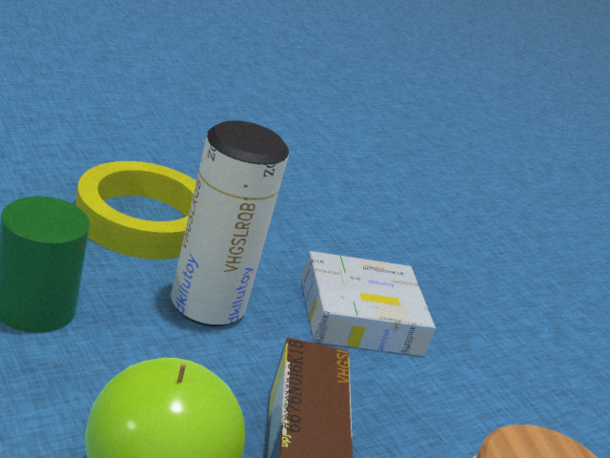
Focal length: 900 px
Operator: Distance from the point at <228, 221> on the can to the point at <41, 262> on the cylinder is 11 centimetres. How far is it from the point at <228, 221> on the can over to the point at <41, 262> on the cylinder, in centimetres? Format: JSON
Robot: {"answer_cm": 11}
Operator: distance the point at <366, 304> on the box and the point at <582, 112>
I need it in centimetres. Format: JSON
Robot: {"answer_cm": 67.9}
